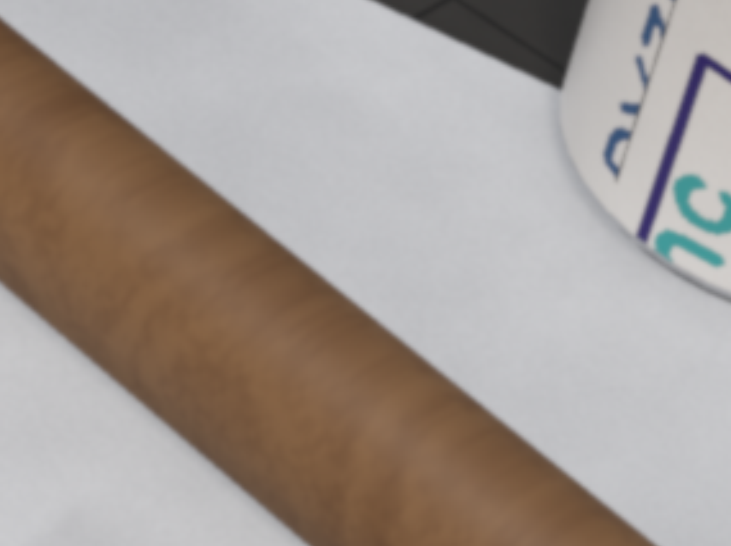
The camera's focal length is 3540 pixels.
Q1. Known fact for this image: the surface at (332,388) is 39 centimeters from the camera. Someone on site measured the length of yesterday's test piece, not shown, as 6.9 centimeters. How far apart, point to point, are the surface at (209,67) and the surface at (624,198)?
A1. Going straight from the surface at (209,67) to the surface at (624,198) covers 5.9 centimeters.

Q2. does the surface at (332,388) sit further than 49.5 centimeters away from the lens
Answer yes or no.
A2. no

